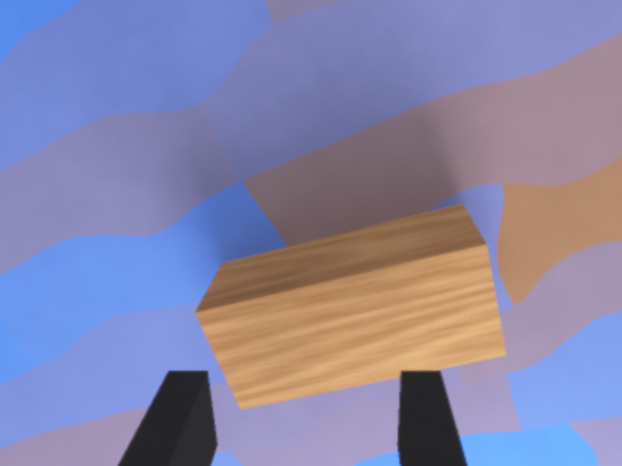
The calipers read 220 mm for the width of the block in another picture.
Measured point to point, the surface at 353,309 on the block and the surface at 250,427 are 91 mm apart.
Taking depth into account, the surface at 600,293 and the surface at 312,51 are 124 mm apart.
